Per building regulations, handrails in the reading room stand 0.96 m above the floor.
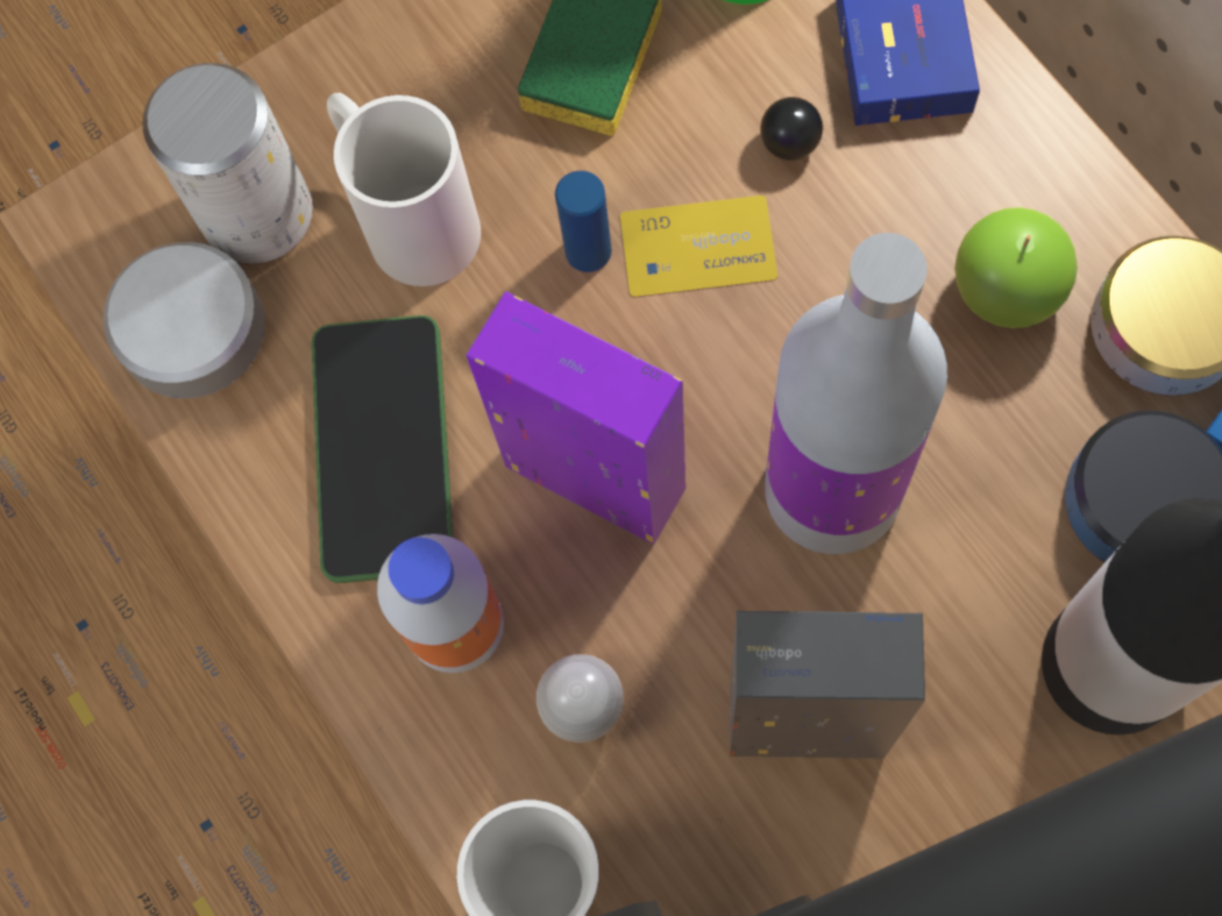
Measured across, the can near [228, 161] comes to 0.063 m.
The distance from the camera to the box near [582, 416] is 0.808 m.
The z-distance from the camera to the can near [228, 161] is 0.915 m.
